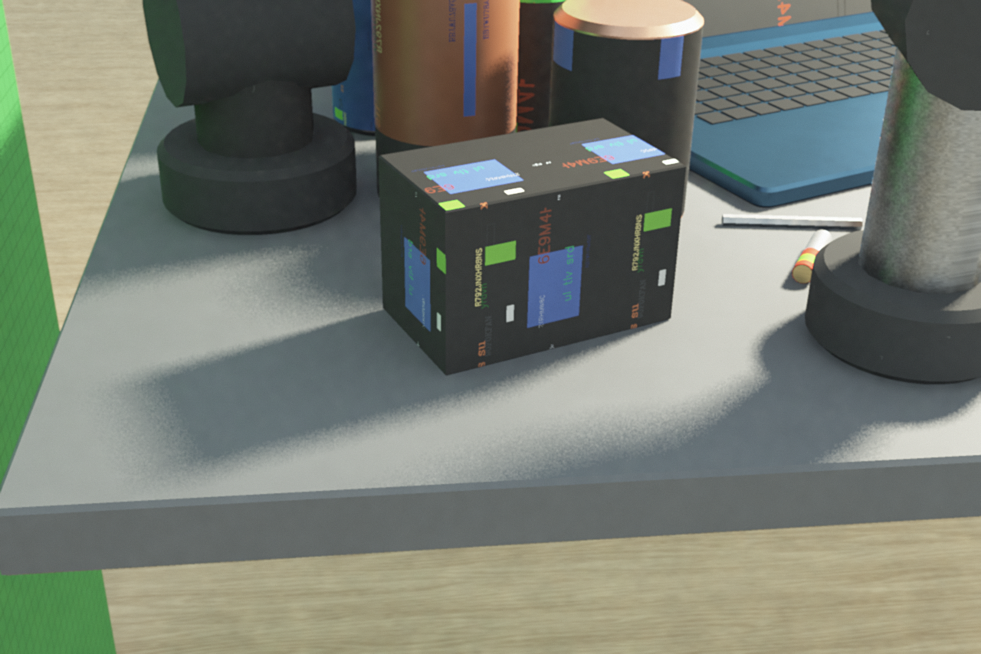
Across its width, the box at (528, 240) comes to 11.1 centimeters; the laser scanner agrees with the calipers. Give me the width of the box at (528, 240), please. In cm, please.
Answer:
11.1 centimeters
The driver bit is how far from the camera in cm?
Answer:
~54.3 centimeters
